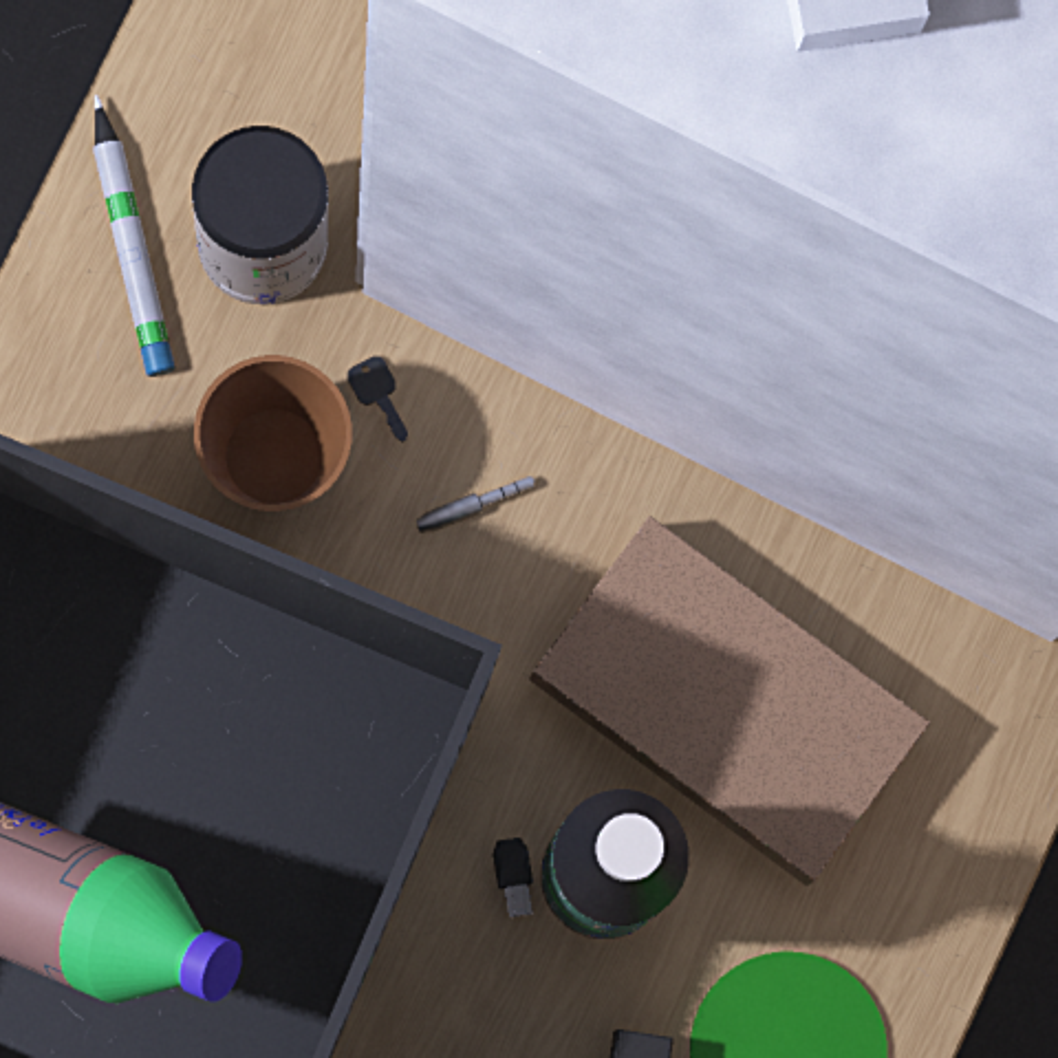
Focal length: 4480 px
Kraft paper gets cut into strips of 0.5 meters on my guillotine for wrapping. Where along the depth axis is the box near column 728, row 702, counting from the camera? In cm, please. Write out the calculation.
Real size ≈ 17.1 cm
Opposite edges: (589, 598), (869, 805)
Size in the image = √((869 − 589)² + (805 − 598)²) = 348 px
Depth = focal length × real size / size in the image = 4480 × 17.1 / 348 = 220.1 cm
